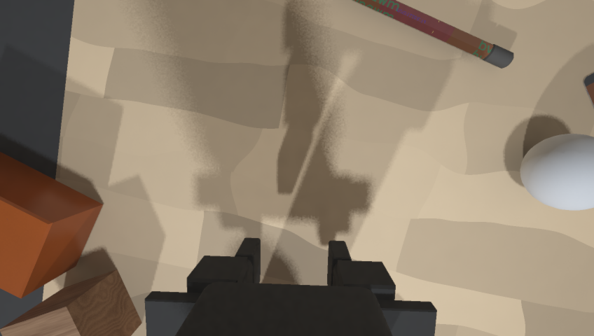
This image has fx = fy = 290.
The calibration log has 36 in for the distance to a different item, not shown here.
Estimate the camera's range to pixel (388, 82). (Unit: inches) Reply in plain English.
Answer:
Maybe 6.6 in.
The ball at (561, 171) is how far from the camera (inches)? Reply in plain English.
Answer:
The ball at (561, 171) sits about 5.4 in away.
